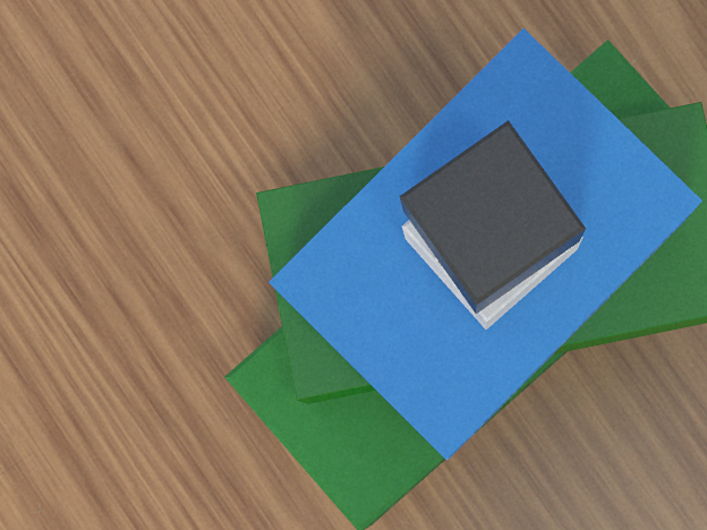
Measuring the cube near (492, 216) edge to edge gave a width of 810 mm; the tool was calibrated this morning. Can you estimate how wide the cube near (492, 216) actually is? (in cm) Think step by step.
810 mm can't be right, so I'll go by the picture.
Depth ≈ 45.3 cm
Endpoints: (435, 257), (549, 176)
Size in pixels = √((549 − 435)² + (257 − 176)²) = 140 px
Focal length ≈ 2080 px
Physical size = depth × size in pixels ÷ focal length = 45.3 × 140 ÷ 2080 = 3.0 cm
